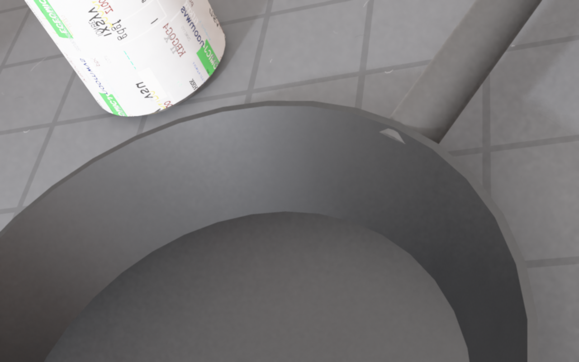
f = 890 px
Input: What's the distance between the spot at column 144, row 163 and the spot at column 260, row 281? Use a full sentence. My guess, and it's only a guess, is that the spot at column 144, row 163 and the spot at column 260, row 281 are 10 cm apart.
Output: The straight-line distance between the spot at column 144, row 163 and the spot at column 260, row 281 is 7 cm.
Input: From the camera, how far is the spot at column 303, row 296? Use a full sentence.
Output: The camera is separated from the spot at column 303, row 296 by 35 cm.
